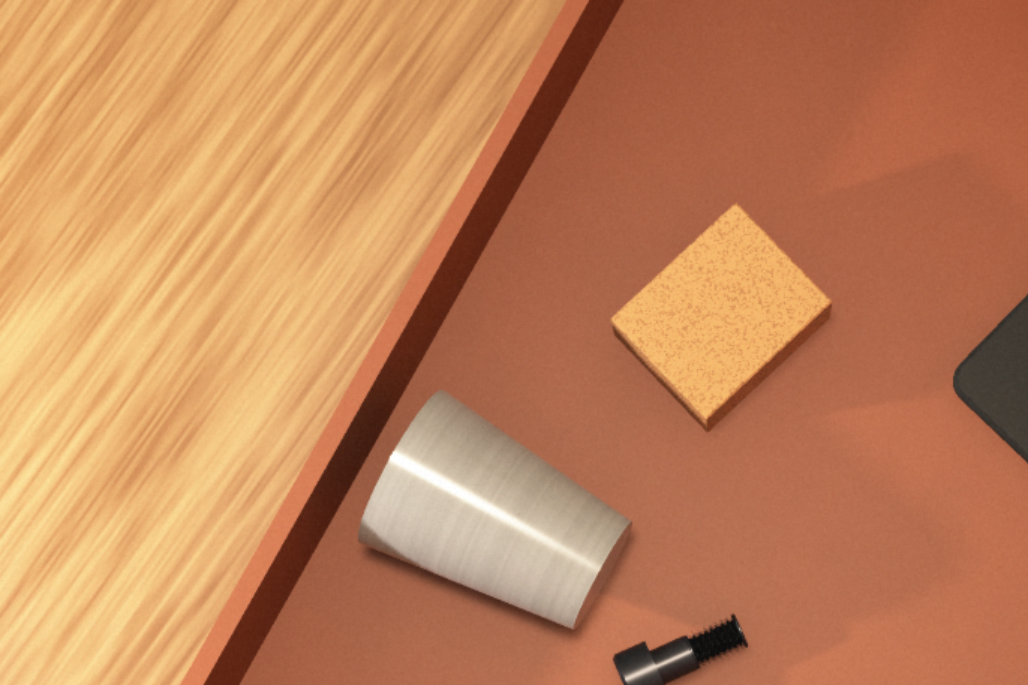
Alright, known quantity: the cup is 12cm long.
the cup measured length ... 12cm.
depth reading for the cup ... 144cm.
